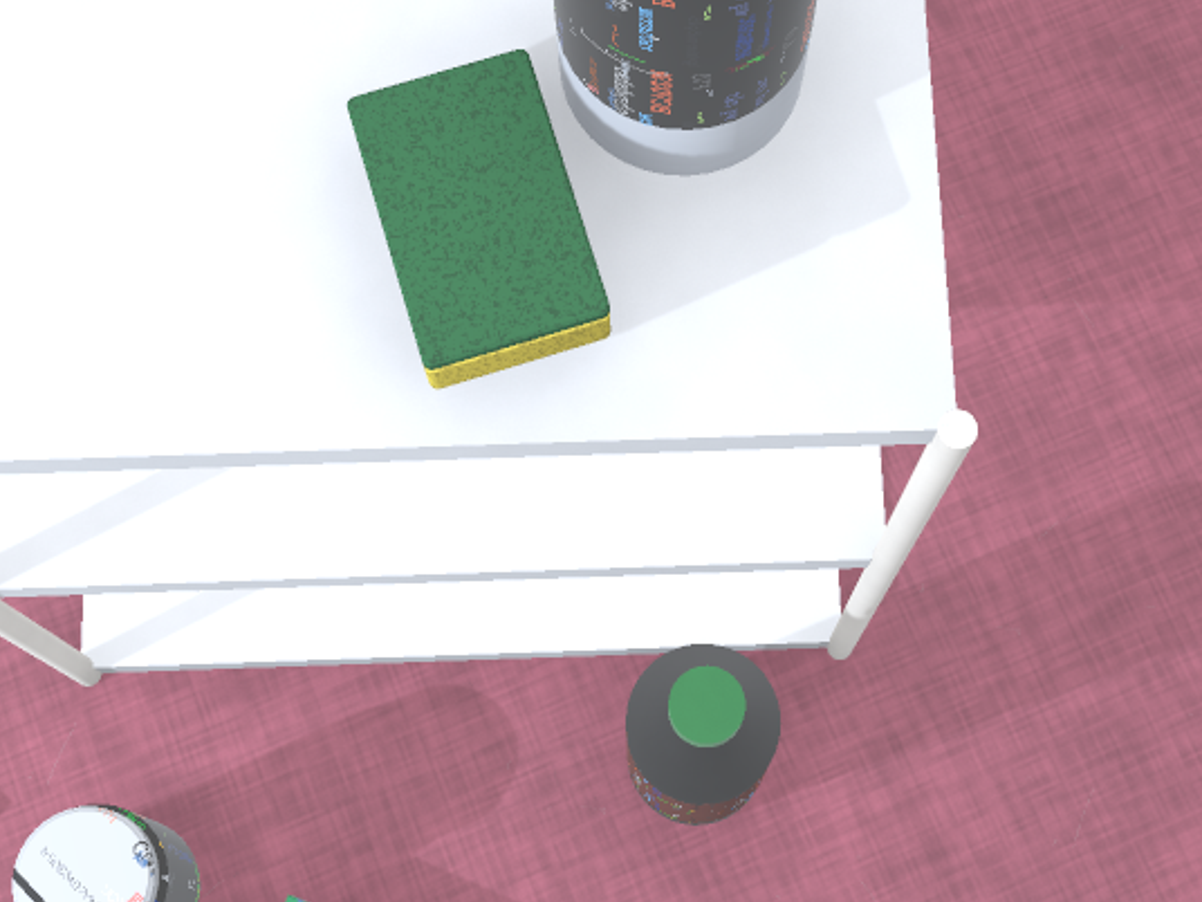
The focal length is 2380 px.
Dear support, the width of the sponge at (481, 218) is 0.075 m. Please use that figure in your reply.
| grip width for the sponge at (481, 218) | 0.075 m. |
